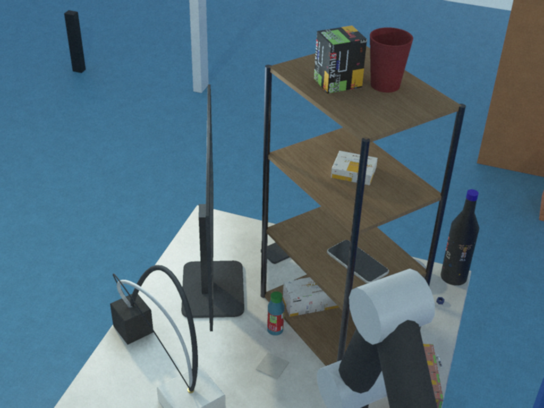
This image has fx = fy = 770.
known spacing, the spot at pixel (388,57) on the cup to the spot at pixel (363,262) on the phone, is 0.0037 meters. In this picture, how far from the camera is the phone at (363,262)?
Somewhere near 1.89 meters.
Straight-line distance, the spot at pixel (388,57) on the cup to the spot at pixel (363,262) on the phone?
Roughly 0.54 meters. The 0.0037 meters figure must have the wrong number or unit.
